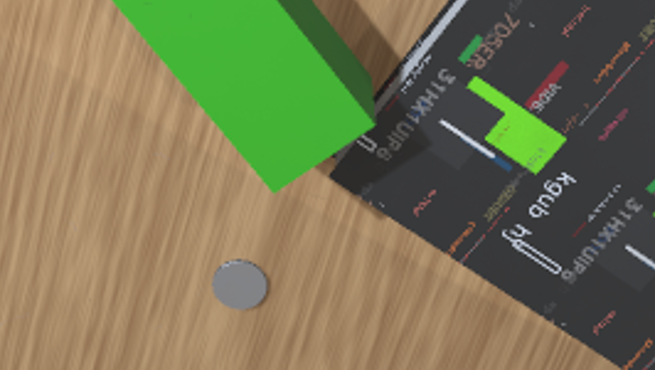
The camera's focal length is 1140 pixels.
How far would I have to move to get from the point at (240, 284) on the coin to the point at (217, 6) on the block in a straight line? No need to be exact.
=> 5in
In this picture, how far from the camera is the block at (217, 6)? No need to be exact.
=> 14in
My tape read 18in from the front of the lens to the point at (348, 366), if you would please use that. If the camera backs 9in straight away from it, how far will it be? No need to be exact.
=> 27in
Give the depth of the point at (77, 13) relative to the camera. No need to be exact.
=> 16in
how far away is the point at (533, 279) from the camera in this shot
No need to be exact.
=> 16in
